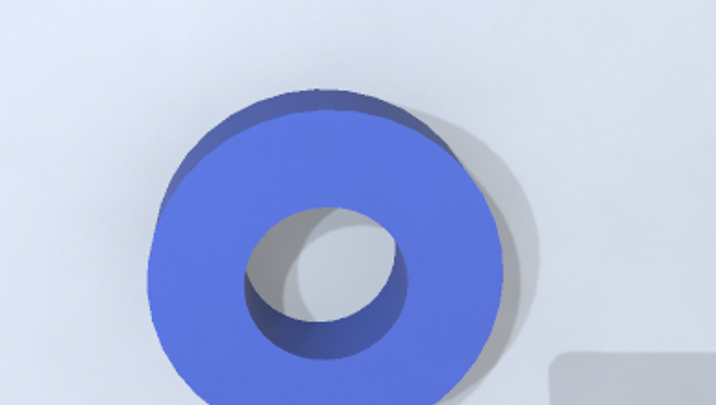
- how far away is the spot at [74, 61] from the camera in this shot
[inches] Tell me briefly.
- Its depth is about 8.4 inches.
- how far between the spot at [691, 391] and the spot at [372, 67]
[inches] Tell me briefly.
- They're about 4.1 inches apart.
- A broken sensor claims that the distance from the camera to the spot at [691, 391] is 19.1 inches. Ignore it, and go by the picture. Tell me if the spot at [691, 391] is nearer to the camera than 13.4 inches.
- yes
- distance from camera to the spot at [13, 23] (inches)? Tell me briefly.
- Roughly 8.2 inches from the viewpoint.
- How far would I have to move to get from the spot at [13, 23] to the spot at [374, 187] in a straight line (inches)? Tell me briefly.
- The distance is about 3 inches.
